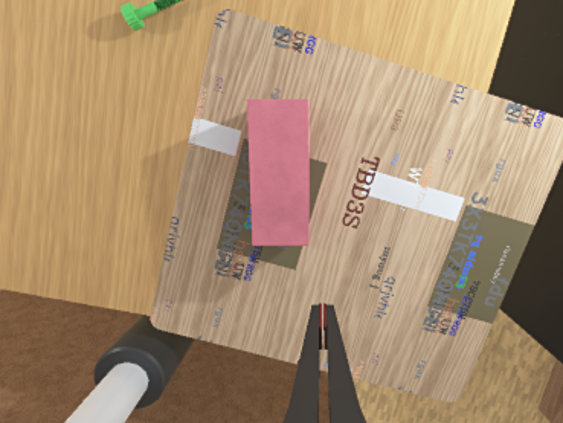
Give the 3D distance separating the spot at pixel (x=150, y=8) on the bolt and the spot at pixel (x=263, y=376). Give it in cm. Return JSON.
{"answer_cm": 74.6}
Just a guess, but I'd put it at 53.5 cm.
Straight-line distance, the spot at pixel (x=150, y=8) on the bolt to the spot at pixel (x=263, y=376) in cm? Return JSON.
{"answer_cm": 74.6}
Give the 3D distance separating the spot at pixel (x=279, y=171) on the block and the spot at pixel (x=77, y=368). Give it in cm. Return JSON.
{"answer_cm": 69.3}
